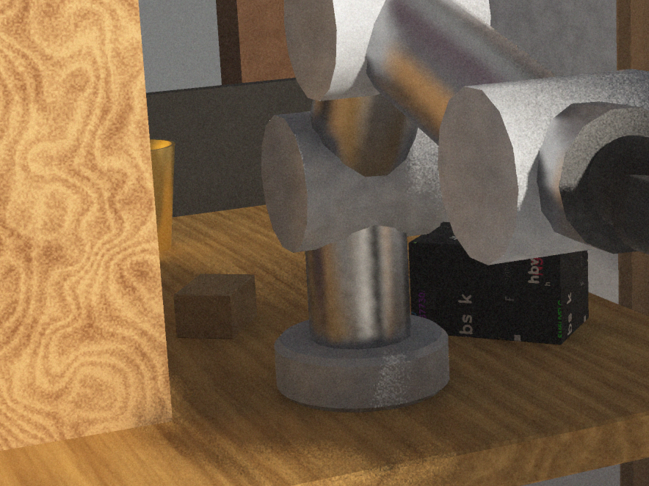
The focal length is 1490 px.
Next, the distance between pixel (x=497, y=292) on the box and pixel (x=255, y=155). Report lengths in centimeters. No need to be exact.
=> roughly 55 centimetres
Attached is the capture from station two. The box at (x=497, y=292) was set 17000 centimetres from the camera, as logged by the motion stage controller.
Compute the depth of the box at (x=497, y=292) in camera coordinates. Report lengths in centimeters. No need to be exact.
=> That 17000 centimetres doesn't fit this picture. I'd estimate 105 centimetres.
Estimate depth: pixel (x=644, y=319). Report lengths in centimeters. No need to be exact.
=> roughly 109 centimetres
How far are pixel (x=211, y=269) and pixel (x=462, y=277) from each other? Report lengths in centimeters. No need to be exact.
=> roughly 32 centimetres
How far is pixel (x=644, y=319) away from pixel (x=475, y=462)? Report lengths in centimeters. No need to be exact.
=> roughly 28 centimetres
